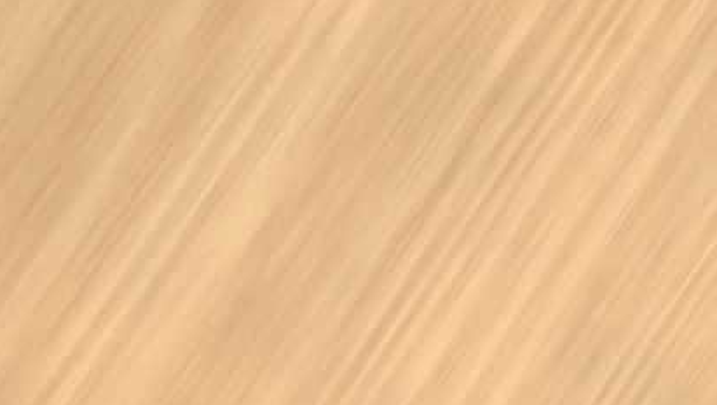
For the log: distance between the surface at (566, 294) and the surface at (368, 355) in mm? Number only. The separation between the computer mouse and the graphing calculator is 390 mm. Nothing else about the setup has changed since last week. 37
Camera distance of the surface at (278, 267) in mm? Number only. 145
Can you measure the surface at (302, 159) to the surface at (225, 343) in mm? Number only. 33
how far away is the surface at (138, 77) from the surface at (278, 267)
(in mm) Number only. 37
